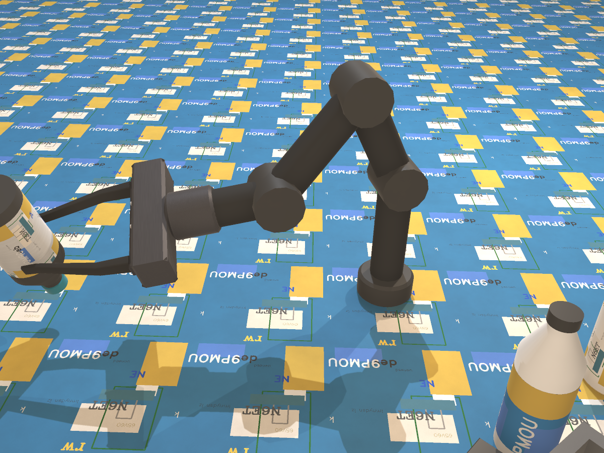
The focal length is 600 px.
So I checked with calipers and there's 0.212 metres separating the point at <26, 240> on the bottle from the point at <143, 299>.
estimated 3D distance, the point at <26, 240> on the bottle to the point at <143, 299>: 0.212 metres
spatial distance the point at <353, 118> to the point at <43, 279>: 0.408 metres
